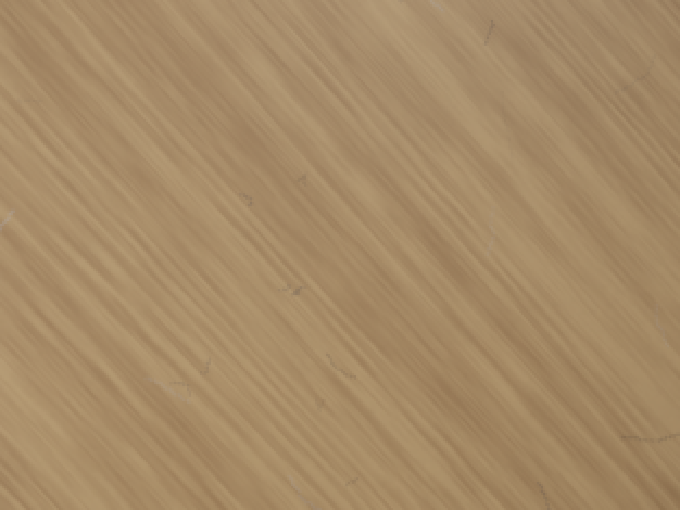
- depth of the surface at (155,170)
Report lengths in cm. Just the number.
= 17.8
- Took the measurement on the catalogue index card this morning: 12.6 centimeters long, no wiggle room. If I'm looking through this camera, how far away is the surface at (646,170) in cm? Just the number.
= 20.1
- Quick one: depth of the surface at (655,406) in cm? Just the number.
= 19.7
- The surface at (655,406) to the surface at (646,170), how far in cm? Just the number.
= 4.2
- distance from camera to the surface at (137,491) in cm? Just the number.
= 17.1
